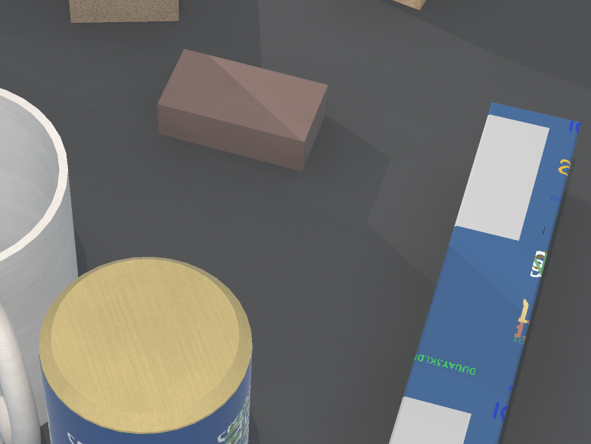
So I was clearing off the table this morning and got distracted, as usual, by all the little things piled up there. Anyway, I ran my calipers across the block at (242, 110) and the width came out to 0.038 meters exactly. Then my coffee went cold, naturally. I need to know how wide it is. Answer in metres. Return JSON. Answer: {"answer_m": 0.038}
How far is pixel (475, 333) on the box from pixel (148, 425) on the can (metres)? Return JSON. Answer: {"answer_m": 0.163}
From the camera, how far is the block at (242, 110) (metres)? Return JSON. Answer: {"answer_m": 0.727}
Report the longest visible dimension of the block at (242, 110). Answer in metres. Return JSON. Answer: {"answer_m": 0.067}
